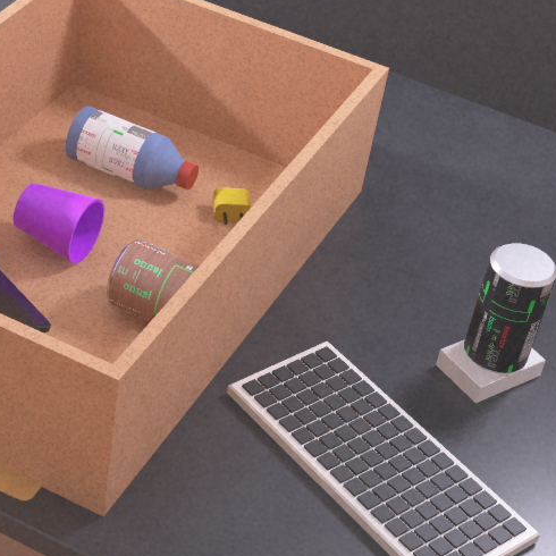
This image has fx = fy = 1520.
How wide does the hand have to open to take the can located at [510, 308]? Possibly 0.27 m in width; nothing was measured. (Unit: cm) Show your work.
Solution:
Depth ≈ 149.6 cm
Endpoints: (478, 298), (541, 318)
Size in pixels = √((541 - 478)² + (318 - 298)²) = 66 px
Physical size = depth × size in pixels / focal length = 149.6 × 66 / 1520 = 6.5 cm
